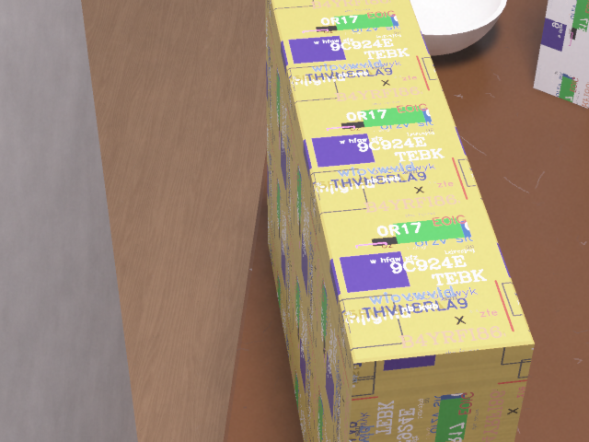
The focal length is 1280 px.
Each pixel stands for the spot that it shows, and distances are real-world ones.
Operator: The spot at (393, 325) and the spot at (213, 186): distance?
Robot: I get 156.7 centimeters.
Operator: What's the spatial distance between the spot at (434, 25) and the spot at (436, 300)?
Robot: Just about 40.2 centimeters.
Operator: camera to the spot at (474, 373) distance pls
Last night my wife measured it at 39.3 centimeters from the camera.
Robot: 39.3 centimeters, going by the figure you gave.
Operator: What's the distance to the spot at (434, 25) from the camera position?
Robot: The camera is 77.2 centimeters from the spot at (434, 25).
